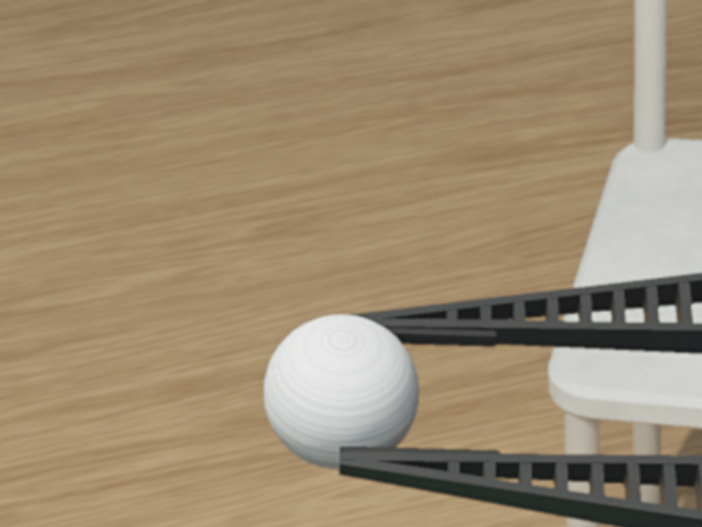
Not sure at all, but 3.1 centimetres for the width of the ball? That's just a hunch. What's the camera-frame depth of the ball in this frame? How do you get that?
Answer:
Actual size: about 3.9 cm
Opposite edges: (268, 418), (411, 361)
Apparent size = sqrt((411 - 268)^2 + (418 - 361)^2) = 154 px
Focal length: about 2160 px
Depth = focal length * actual size / apparent size = 2160 * 3.9 / 154 = 54.7 cm
